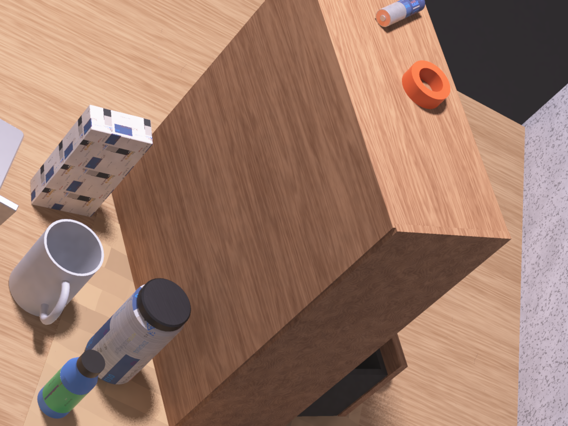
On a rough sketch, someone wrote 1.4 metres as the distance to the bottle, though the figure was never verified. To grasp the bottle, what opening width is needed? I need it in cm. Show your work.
Distance: about 192.8 cm
Edge pixels: (59, 370), (84, 396)
Span in the image = sqrt((84 - 59)^2 + (396 - 370)^2) = 36 px
Focal length: about 1670 px
Real span = distance * span in the image / focal length = 192.8 * 36 / 1670 = 4.2 cm
